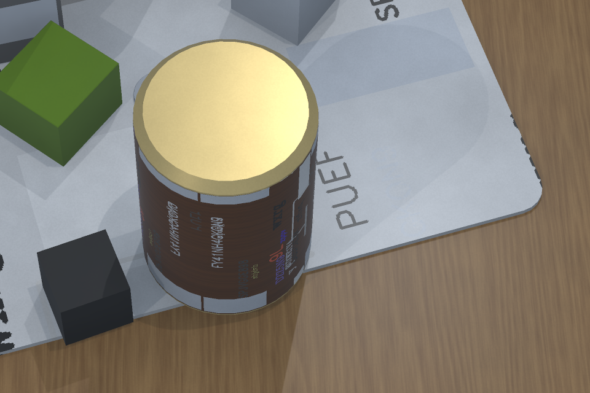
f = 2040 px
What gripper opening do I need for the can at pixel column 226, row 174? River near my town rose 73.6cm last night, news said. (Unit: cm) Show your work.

Distance ≈ 82.9 cm
Edges: (137, 177), (314, 177)
Span in pixels = 314 - 137 = 177 px
Physical span = distance × span in pixels / focal length = 82.9 × 177 / 2040 = 7.2 cm
